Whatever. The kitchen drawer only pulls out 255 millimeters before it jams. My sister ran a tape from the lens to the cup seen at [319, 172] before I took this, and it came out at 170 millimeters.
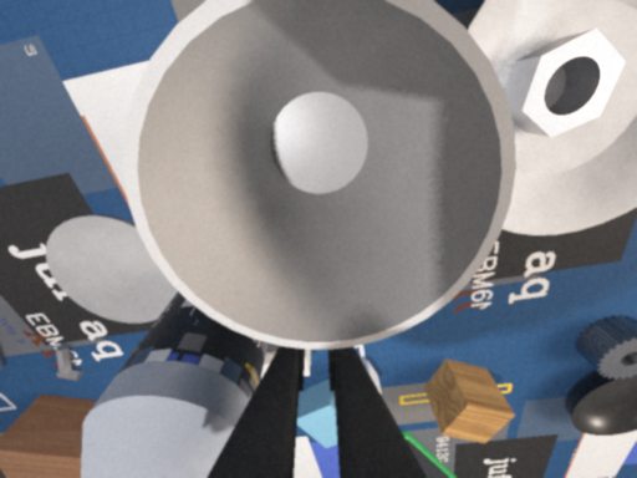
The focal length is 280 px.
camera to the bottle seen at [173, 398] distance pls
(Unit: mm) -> 105 millimeters from the camera.
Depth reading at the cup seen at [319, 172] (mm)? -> It's 170 millimeters away.
